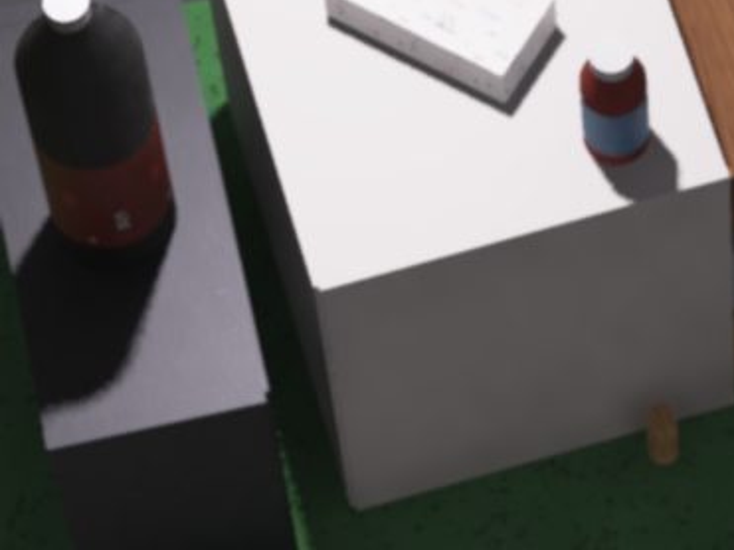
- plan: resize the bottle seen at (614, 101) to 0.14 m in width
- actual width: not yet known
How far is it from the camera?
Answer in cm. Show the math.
Physical size ≈ 4.6 cm
Endpoints: (579, 102), (647, 97)
Size in the image = √((647 − 579)² + (102 − 97)²) = 68 px
Focal length ≈ 5780 px
Depth = focal length × physical size / size in the image = 5780 × 4.6 / 68 = 391.0 cm
